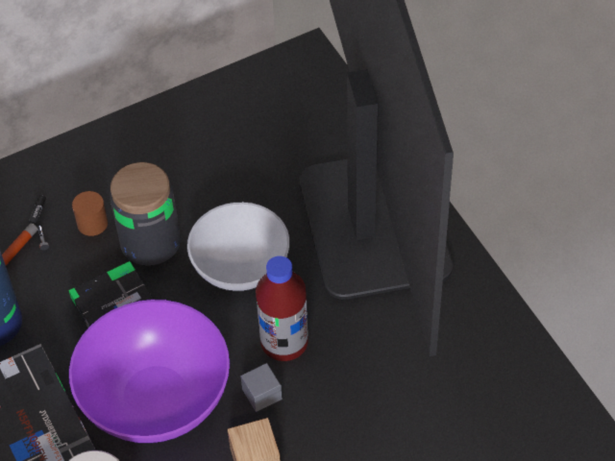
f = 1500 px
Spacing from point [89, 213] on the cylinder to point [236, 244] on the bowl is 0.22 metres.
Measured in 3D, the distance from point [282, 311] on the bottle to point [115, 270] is 0.3 metres.
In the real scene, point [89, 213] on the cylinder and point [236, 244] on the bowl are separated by 0.22 metres, point to point.
